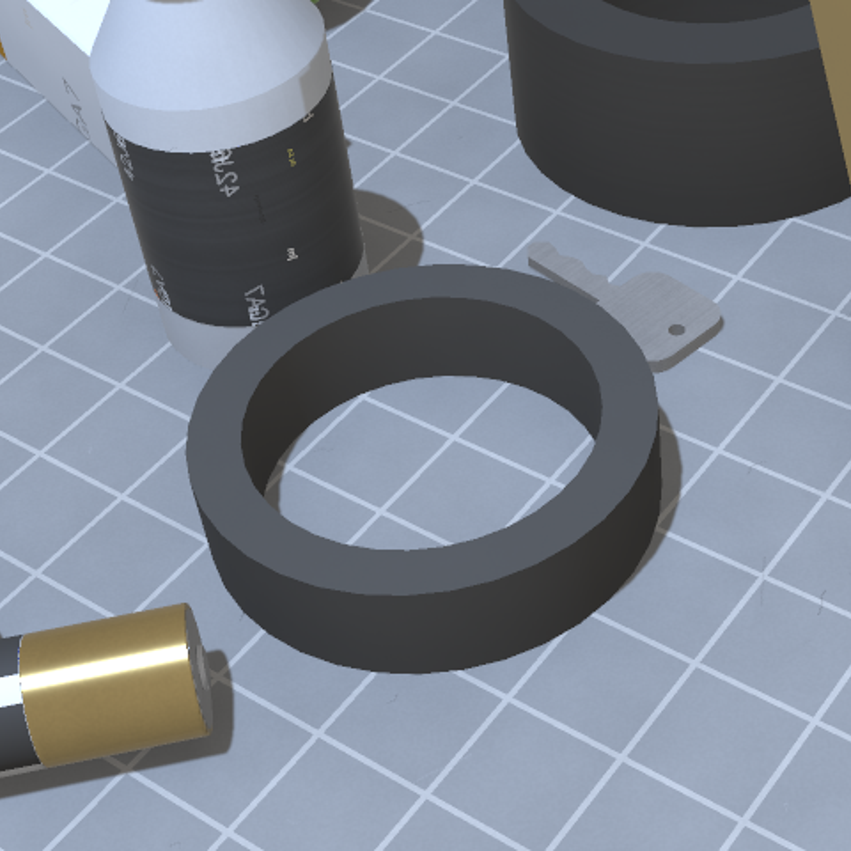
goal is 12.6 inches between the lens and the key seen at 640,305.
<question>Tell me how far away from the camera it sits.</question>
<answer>17.1 inches.</answer>
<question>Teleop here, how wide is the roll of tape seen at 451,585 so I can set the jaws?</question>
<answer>3.8 inches.</answer>
